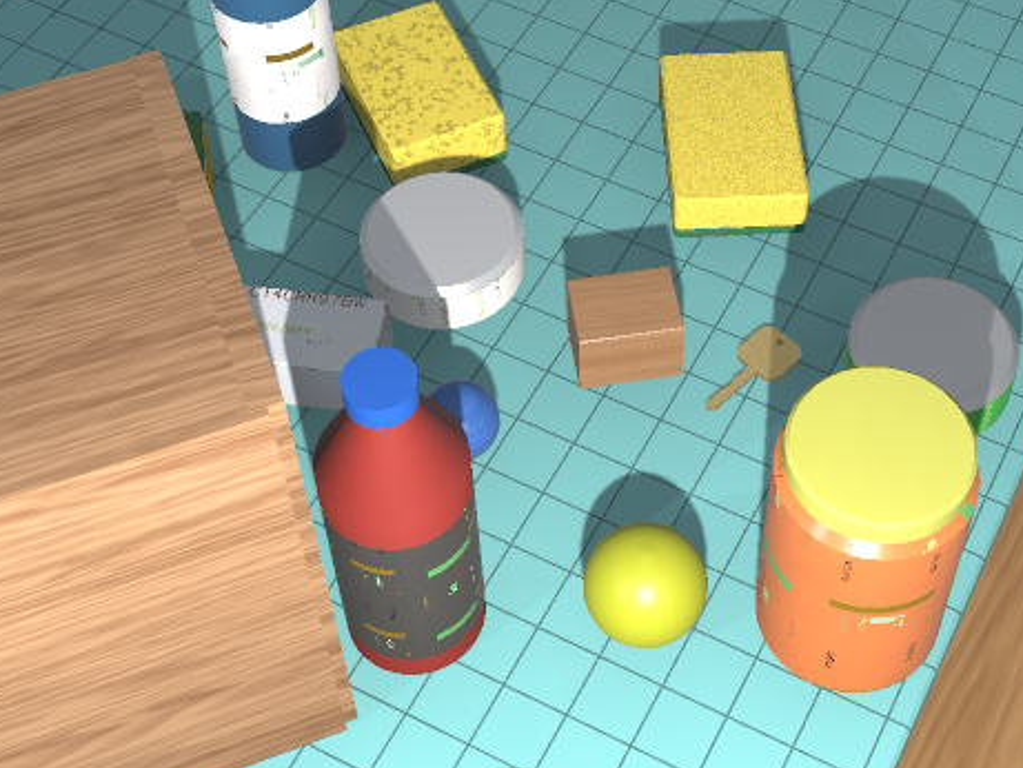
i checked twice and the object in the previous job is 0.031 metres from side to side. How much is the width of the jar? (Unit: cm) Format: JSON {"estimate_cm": 8.1}
